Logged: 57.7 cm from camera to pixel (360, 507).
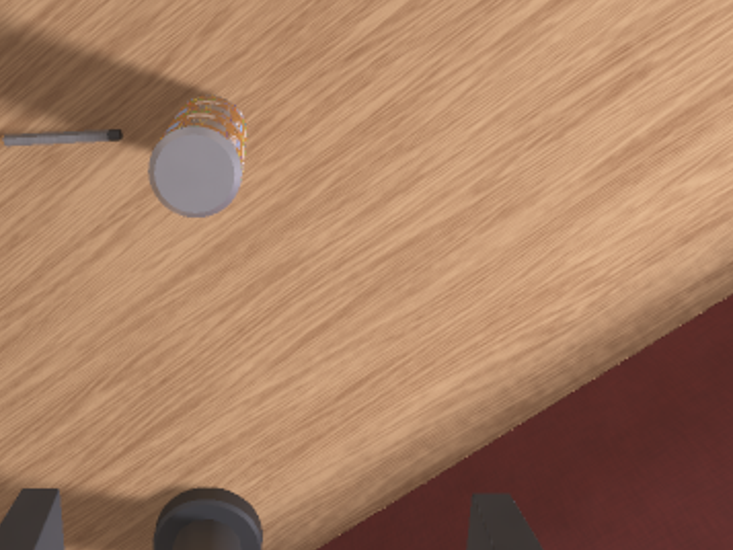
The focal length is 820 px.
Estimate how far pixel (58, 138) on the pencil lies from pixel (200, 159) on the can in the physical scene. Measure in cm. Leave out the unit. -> 14
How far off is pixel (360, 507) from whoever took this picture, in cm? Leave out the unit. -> 57.7
